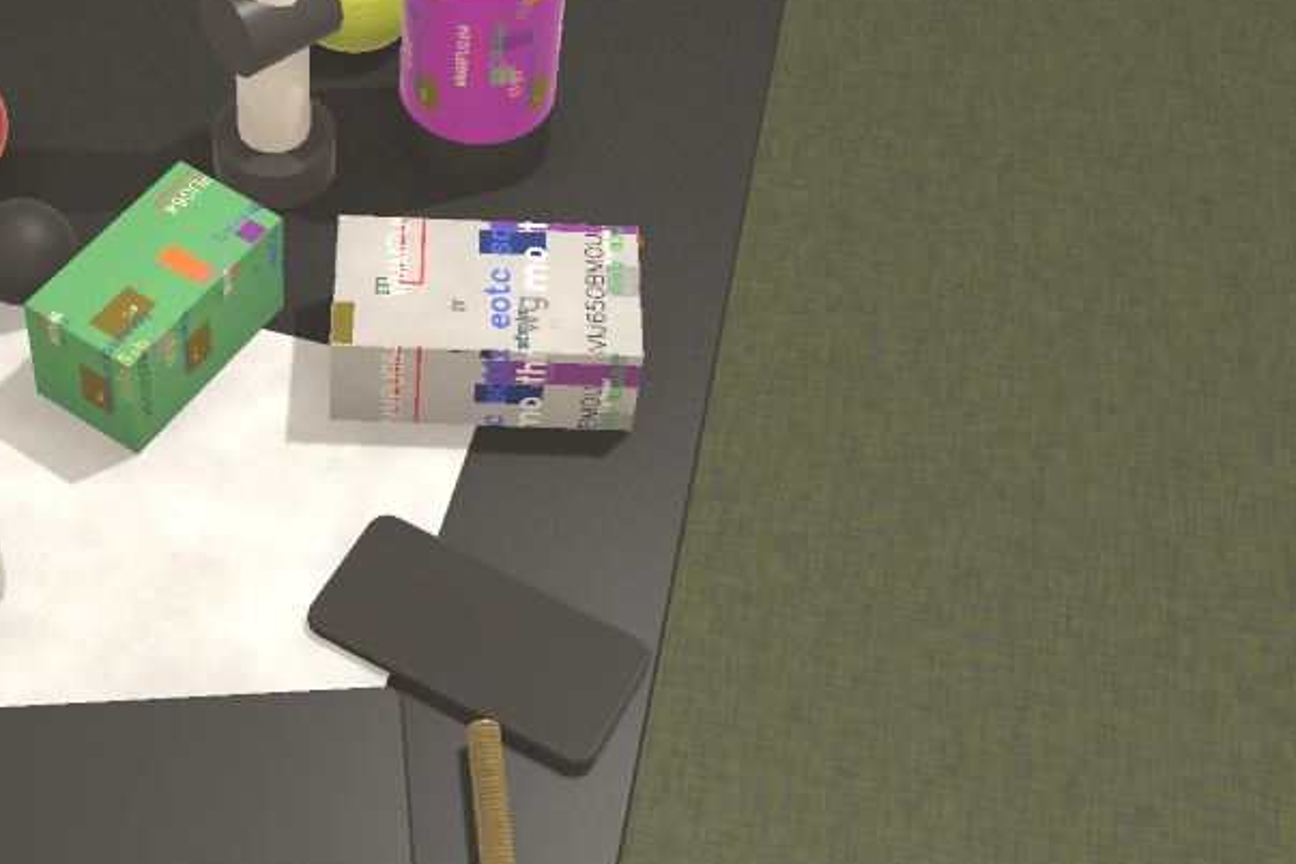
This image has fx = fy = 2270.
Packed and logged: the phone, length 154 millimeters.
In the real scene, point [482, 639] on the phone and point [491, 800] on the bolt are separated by 88 millimeters, point to point.
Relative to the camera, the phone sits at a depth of 1078 millimeters.
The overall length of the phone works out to 154 millimeters.
